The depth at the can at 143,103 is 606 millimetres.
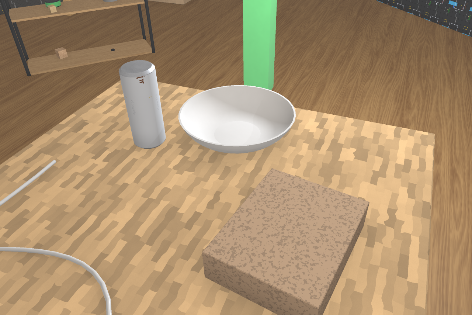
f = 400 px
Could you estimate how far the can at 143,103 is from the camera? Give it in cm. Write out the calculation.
Depth = 60.6 cm (from the question)
So the depth is 60.6 cm.
